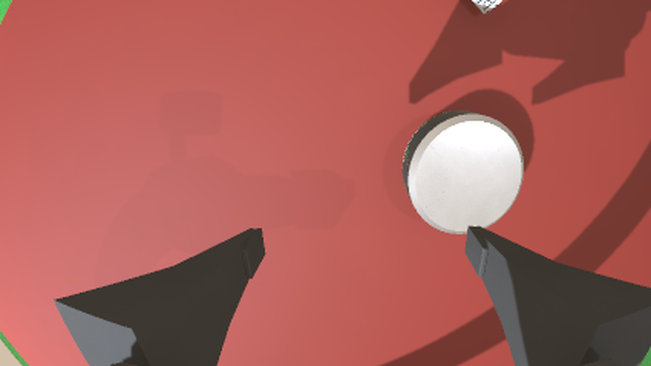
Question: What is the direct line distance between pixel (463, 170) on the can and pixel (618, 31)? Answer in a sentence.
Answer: That's roughly 21.1cm.

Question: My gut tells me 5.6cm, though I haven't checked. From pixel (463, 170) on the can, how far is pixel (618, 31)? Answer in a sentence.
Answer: That's roughly 21.1cm.

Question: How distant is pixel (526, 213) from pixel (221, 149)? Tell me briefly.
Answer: 25.6cm or so.

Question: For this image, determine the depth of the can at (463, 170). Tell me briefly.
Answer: Approximately 19.4cm.

